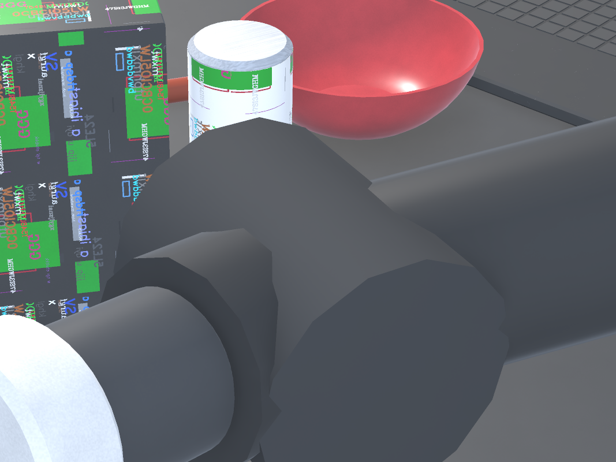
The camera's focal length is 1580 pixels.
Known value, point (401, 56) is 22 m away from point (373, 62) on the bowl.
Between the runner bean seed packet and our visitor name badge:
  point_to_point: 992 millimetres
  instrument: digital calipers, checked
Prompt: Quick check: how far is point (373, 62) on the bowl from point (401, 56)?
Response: About 22 millimetres, going by the photo. Is 22 m a typo?

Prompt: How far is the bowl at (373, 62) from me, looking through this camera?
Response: around 1201 millimetres

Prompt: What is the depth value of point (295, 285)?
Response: around 533 millimetres

